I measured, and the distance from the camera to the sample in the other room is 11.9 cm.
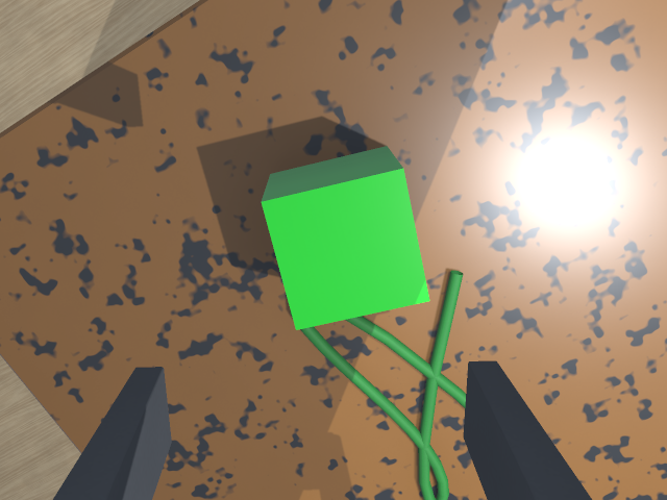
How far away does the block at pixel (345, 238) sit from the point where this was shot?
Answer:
21.9 cm
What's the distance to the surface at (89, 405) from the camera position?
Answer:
29.1 cm
